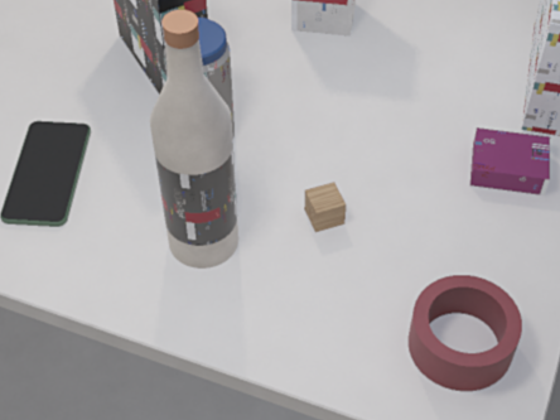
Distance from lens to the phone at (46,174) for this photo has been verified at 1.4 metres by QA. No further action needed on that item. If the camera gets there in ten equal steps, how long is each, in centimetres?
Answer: It works out to 14 cm.
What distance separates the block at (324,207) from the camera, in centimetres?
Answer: It's 131.6 cm away.
